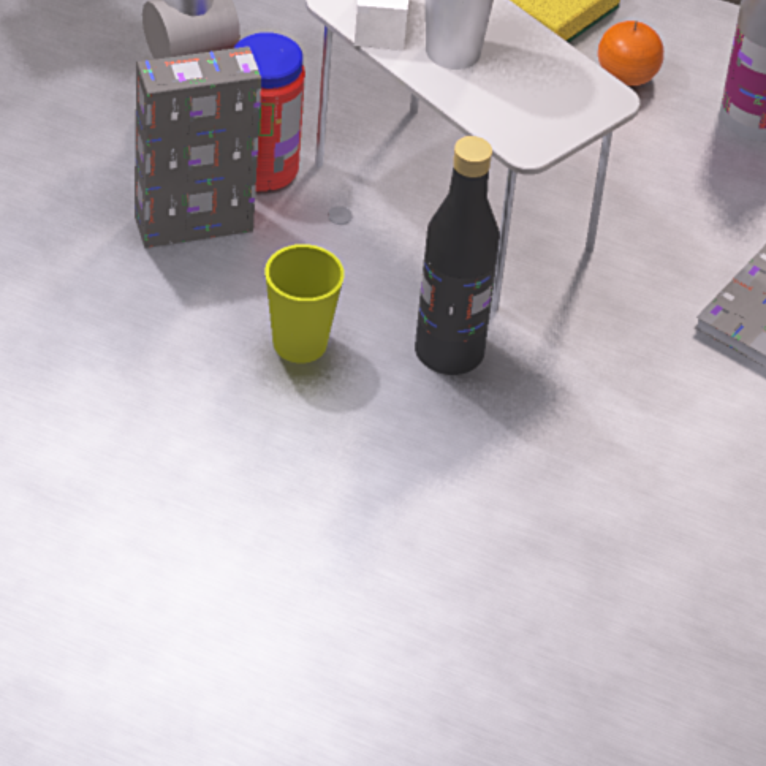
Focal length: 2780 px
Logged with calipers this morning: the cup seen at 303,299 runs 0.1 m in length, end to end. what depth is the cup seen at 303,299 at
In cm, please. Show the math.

Physical size = 10.0 cm (as stated)
Endpoints: (283, 357), (311, 245)
Size in the image = √((311 − 283)² + (357 − 245)²) = 115 px
Distance = focal length × physical size / size in the image = 2780 × 10.0 / 115 = 241.7 cm
